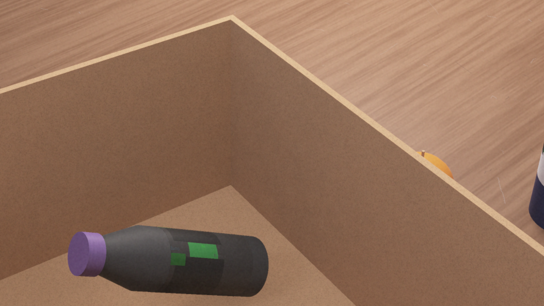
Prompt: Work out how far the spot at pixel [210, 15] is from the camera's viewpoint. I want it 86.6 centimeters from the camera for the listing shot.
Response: about 110.2 centimeters

